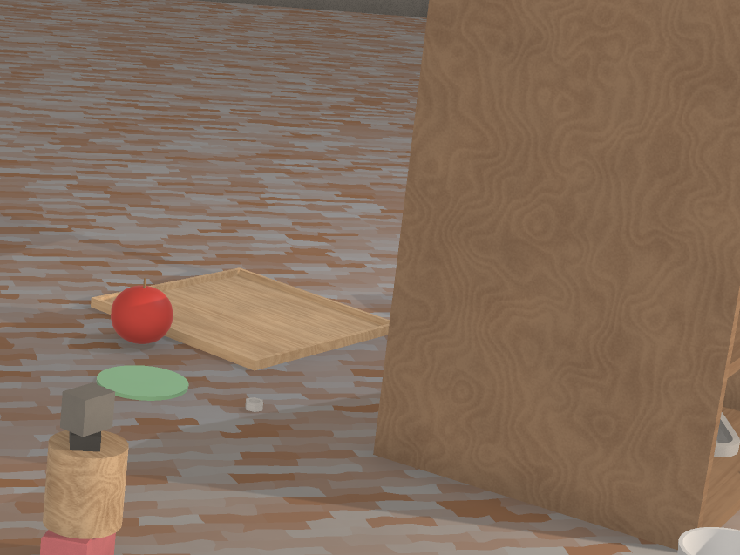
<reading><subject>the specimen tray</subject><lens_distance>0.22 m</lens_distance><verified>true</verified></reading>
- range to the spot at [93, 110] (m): 3
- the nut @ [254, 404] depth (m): 1.7
